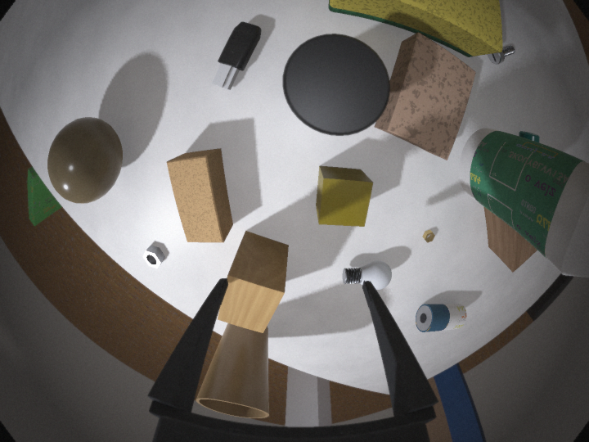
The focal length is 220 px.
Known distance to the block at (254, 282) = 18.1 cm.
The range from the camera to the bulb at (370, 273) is 23.4 cm.
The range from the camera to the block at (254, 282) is 18.1 cm.
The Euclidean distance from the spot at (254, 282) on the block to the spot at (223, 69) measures 18.5 cm.
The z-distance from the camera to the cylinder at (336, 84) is 9.4 cm.
